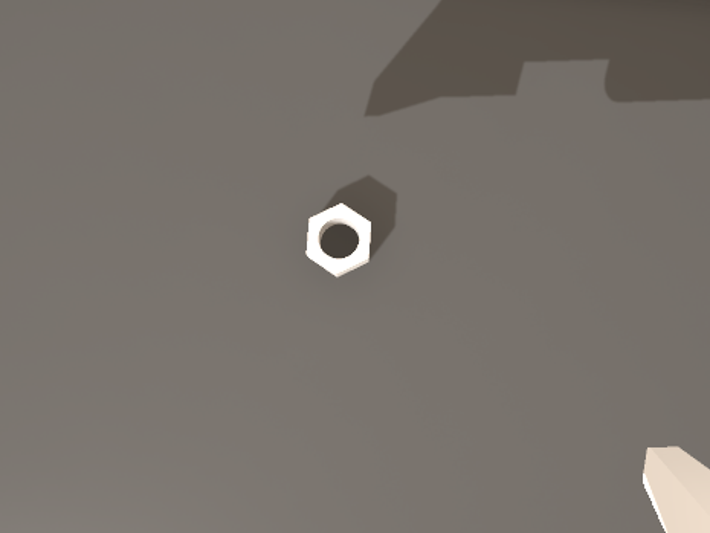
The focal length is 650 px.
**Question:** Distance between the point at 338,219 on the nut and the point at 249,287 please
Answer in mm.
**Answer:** 30

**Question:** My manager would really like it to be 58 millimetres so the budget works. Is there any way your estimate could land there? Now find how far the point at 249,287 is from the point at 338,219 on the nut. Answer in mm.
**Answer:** 30

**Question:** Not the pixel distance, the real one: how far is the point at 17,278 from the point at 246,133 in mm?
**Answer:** 72

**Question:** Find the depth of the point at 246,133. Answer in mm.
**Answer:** 180

